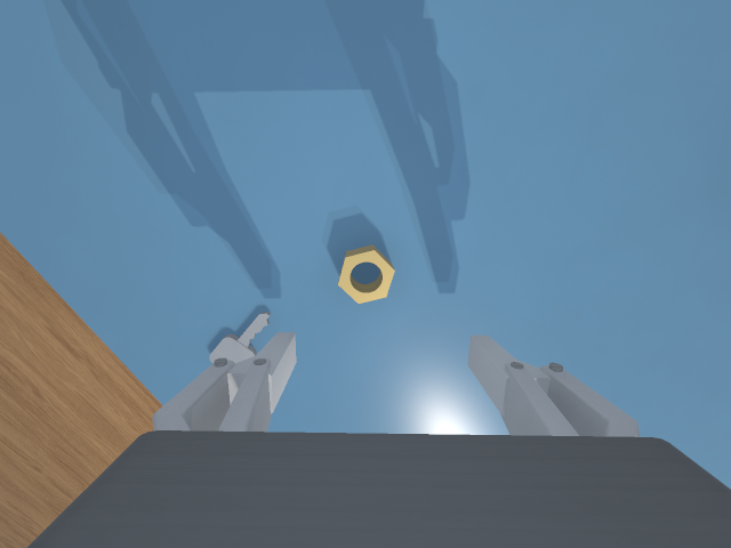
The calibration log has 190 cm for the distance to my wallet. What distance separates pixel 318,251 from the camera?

Roughly 15.6 cm.

